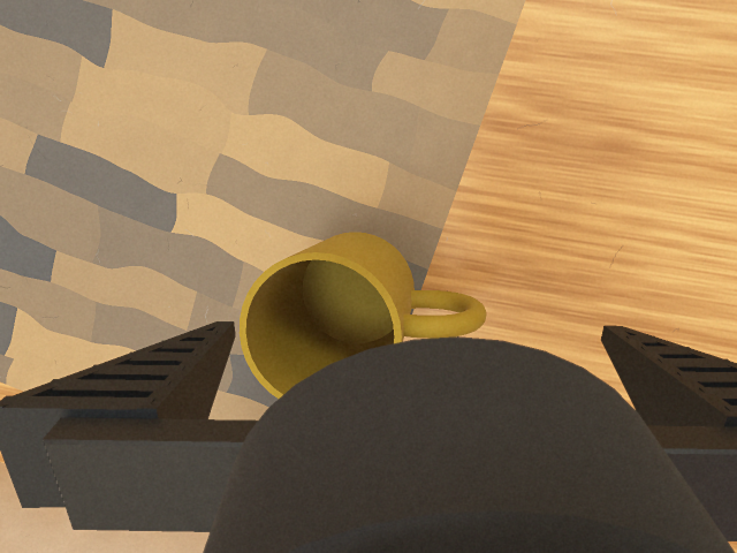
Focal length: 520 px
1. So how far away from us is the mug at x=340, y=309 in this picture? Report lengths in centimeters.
I'd say 30.2 cm.
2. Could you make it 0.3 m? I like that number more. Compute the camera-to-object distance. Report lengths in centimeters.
That's 30.2 cm.
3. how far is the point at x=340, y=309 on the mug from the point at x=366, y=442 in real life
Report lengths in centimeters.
They're about 25.4 cm apart.
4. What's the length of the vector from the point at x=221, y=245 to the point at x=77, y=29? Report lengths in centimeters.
Estimated: 15 cm.
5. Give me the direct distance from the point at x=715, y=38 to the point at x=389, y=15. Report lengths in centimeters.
Estimated: 16.3 cm.
